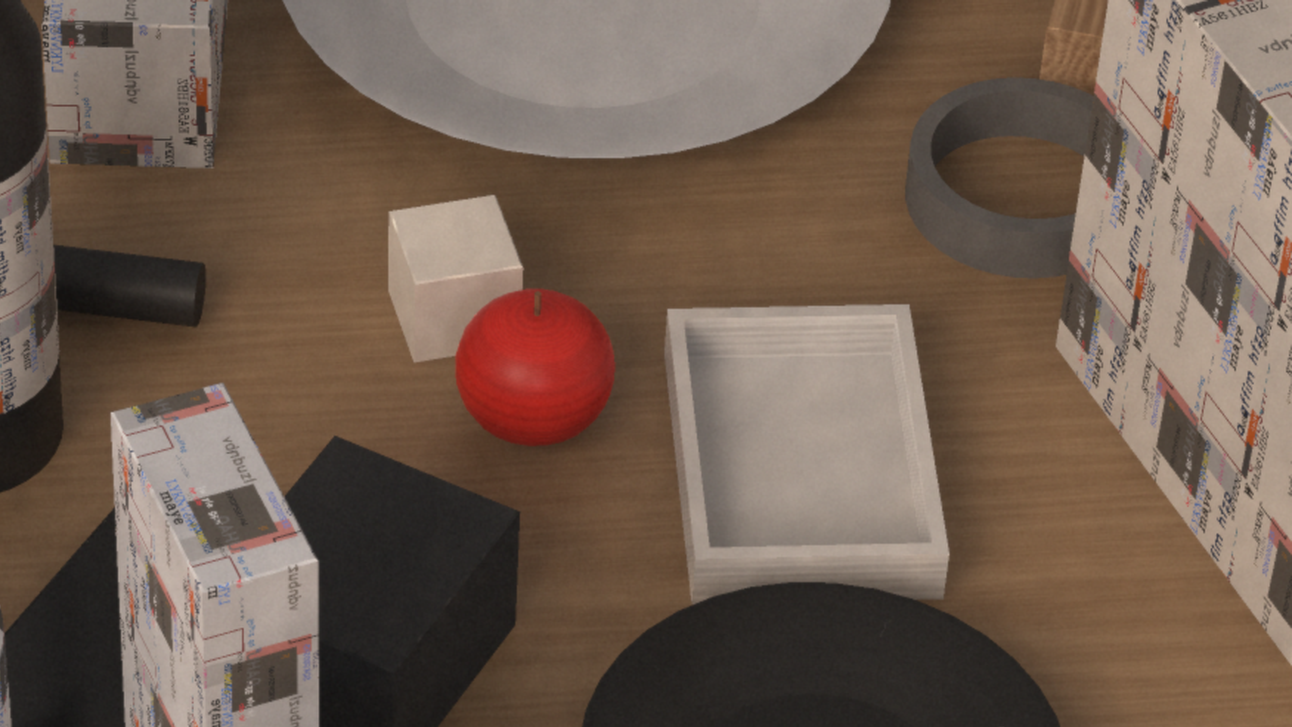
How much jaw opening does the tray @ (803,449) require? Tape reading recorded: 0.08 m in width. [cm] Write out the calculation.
True size = 8.0 cm (from the question)
There's nothing to calculate: the width is 8.0 cm.
